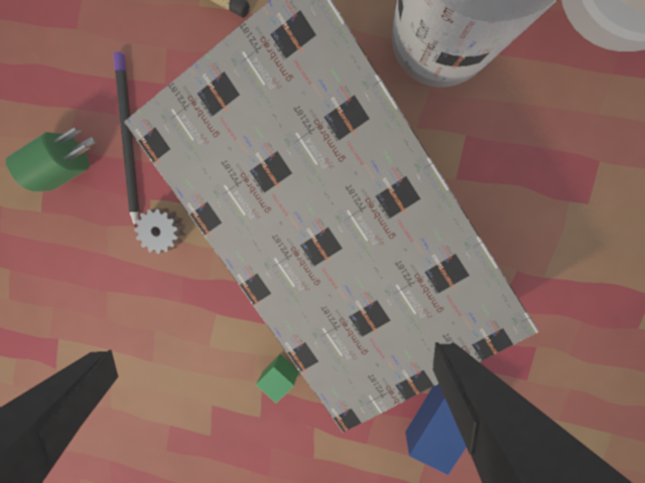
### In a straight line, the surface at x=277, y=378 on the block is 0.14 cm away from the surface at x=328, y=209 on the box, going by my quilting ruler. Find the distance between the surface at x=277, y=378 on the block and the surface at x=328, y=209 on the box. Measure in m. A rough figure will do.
I think there's been a mix-up: it looks like 0.14 m, not 0.14 cm.

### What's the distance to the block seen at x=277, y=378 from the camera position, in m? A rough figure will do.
I'd say 0.27 m.

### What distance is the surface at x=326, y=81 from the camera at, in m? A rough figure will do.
The depth is 0.2 m.

